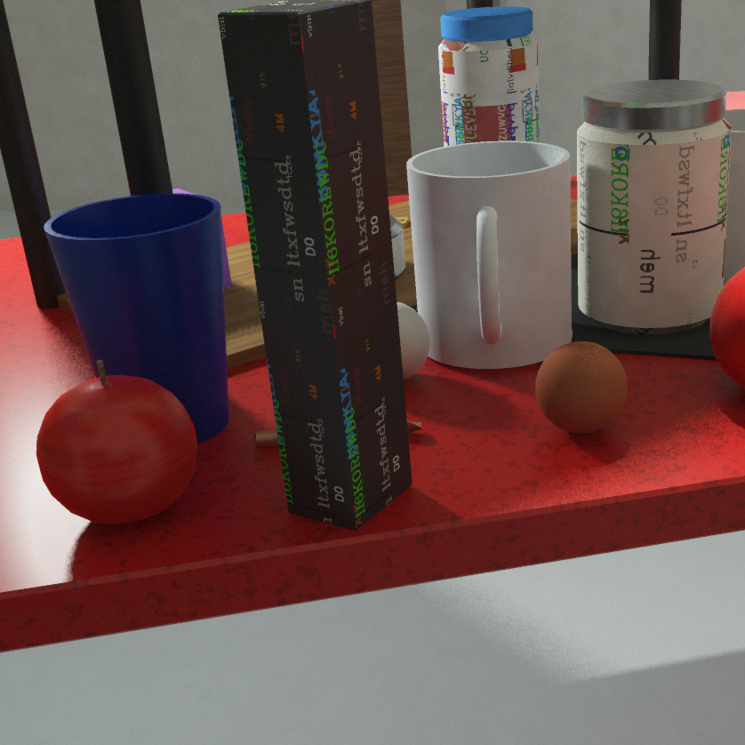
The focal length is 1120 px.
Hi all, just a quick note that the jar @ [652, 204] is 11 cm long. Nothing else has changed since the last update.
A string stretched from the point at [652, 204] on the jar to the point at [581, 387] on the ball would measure 11.3 cm.
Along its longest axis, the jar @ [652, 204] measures 11 cm.
